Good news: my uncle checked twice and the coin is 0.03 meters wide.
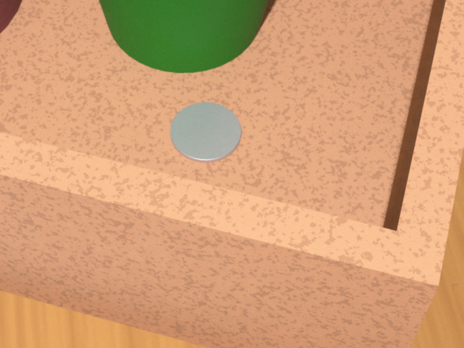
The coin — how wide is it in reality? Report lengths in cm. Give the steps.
True size ~ 3.0 cm, as given
So the width is 3.0 cm.
